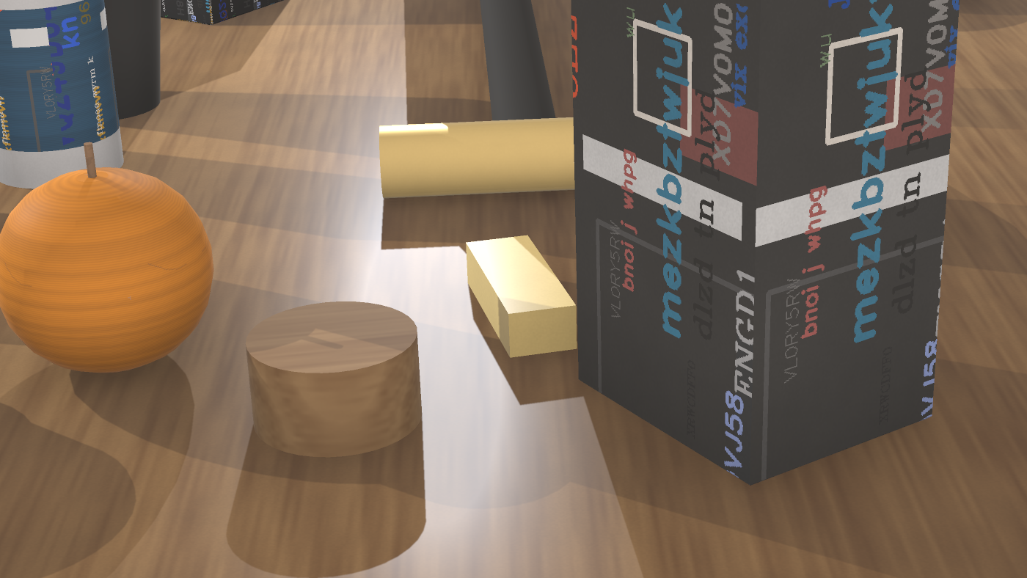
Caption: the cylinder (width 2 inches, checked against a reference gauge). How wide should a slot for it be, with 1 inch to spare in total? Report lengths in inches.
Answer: 3 inches
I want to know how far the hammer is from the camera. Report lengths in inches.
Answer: 28.2 inches
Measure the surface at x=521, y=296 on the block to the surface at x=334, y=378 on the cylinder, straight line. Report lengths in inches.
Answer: 3.8 inches
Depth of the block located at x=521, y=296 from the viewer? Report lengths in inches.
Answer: 23.5 inches
